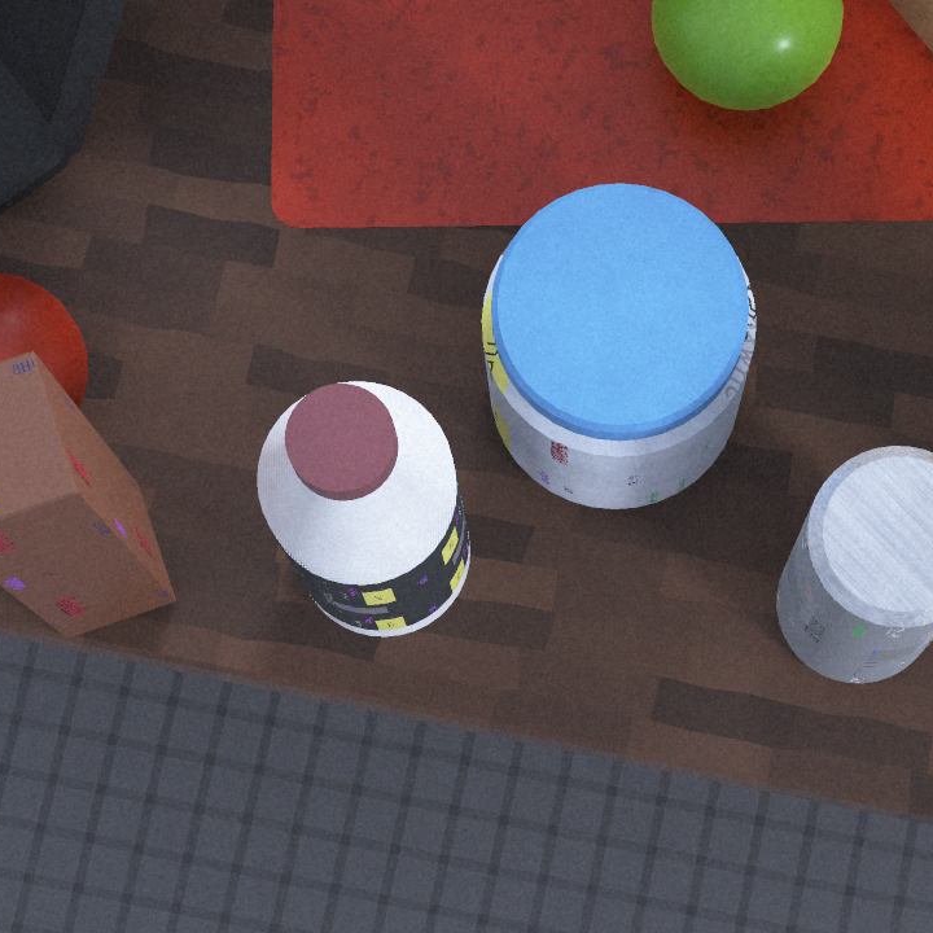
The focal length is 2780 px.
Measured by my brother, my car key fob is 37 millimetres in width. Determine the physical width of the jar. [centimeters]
Approx. 8.2 centimetres.
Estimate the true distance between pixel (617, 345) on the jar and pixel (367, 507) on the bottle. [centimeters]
Approx. 10.1 centimetres.
